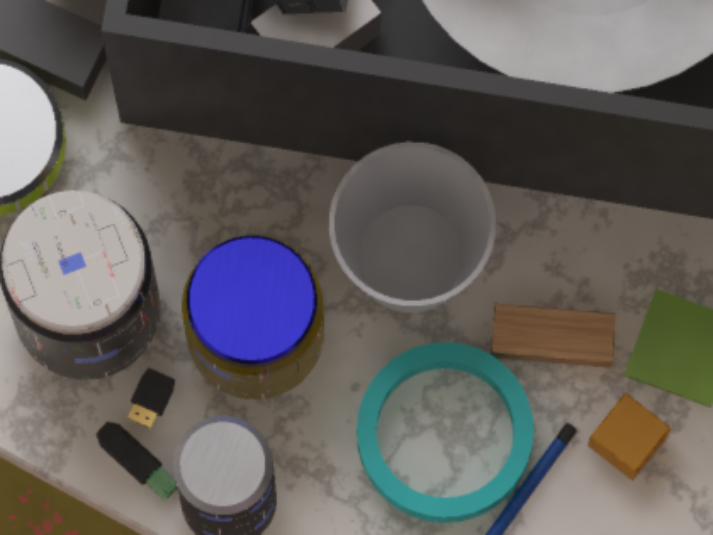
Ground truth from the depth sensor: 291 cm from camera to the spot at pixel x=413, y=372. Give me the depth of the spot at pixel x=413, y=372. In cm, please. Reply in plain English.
The distance from the camera to the spot at pixel x=413, y=372 is 291 cm.
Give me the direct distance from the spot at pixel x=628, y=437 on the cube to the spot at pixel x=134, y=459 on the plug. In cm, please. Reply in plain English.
A string stretched from the spot at pixel x=628, y=437 on the cube to the spot at pixel x=134, y=459 on the plug would measure 27 cm.
